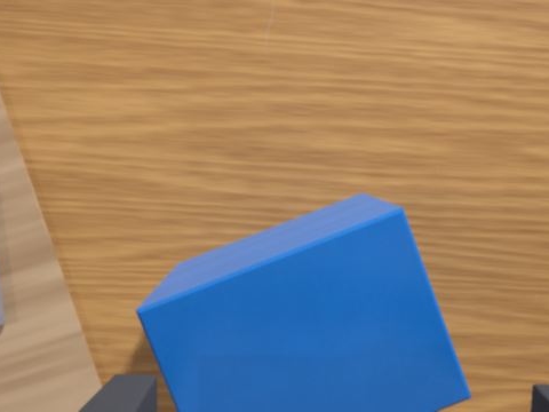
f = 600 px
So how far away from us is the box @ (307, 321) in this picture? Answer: 13.8 cm
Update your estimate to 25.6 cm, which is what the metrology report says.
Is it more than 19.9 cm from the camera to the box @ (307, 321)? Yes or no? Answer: Yes
